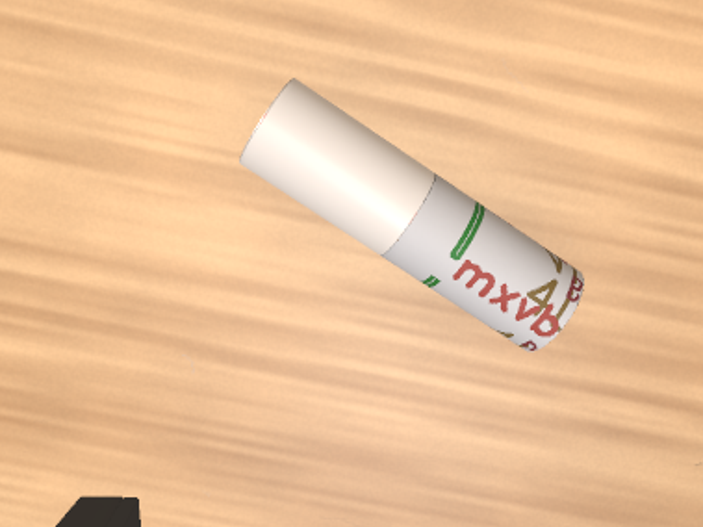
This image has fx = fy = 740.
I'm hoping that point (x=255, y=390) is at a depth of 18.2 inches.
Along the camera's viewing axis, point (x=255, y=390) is 6.1 inches out.
